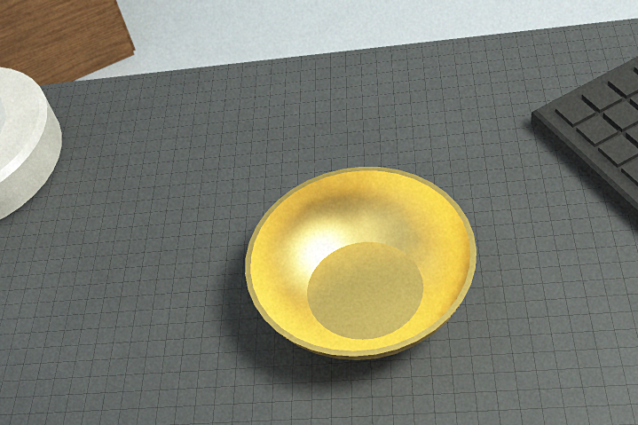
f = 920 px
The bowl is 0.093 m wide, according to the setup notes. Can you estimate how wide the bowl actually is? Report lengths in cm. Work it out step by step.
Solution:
Actual size = 9.3 cm (as stated)
Answer: 9.3 cm
